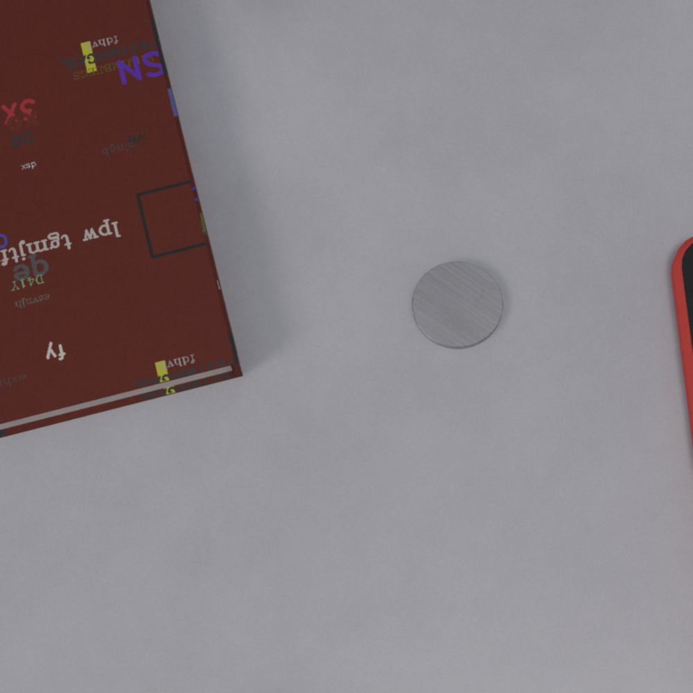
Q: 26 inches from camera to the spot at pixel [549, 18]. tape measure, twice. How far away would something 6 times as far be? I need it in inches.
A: 156 inches
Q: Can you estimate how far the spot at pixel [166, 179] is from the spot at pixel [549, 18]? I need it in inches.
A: Approximately 6.3 inches
